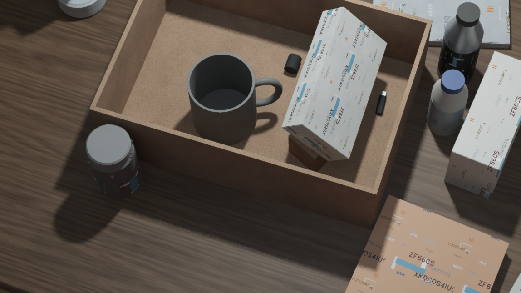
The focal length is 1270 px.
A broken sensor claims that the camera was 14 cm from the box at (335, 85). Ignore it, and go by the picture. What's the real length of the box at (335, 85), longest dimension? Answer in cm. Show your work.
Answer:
Distance from the camera ≈ 164.6 cm
Edges: (312, 149), (358, 20)
Span in pixels = sqrt((358 - 312)^2 + (149 - 20)^2) = 137 px
Physical span = distance from the camera * span in pixels / focal length = 164.6 * 137 / 1270 = 17.8 cm
